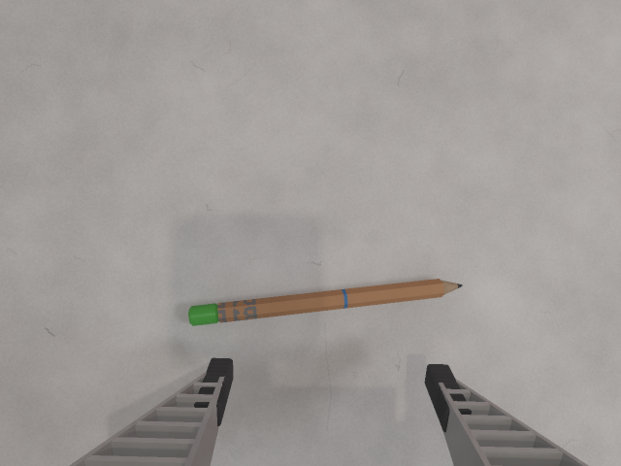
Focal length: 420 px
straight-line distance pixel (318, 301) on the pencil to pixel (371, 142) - 7.3cm
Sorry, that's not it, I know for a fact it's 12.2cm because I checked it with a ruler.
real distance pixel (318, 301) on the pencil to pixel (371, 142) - 12.2cm
